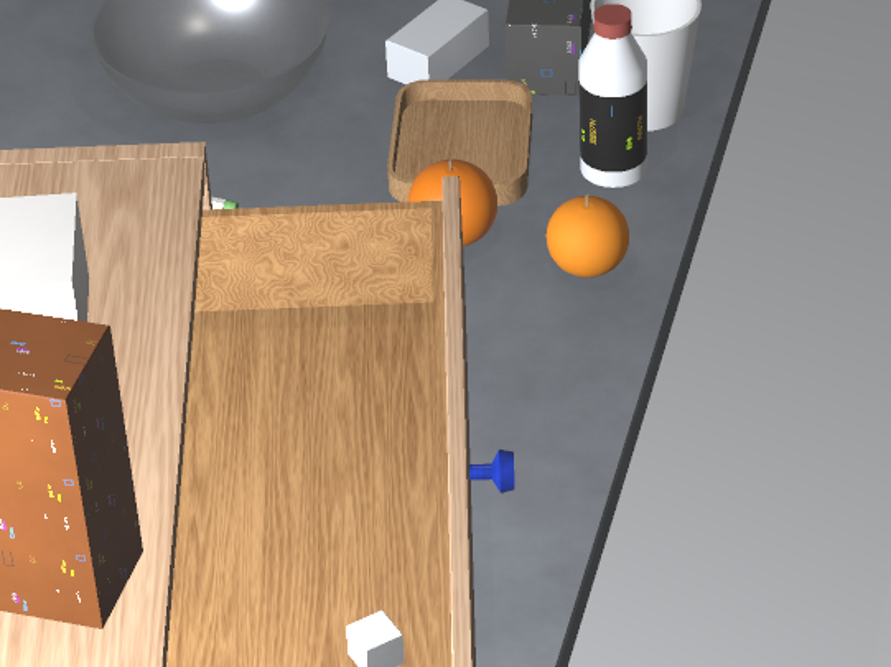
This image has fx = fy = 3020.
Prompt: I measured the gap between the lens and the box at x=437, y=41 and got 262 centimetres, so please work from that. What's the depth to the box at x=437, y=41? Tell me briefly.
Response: 262 centimetres, going by the figure you gave.

